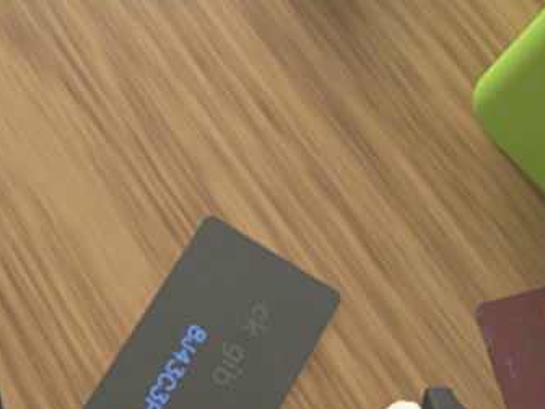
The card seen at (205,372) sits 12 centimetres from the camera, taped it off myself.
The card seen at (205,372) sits 12 centimetres from the camera.
